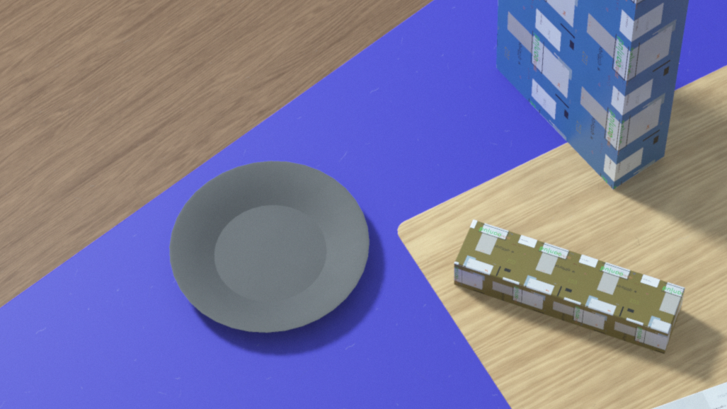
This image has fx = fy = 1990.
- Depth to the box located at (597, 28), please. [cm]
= 165
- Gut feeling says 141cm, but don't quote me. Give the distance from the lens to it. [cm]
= 165
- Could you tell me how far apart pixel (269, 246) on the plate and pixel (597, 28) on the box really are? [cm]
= 36
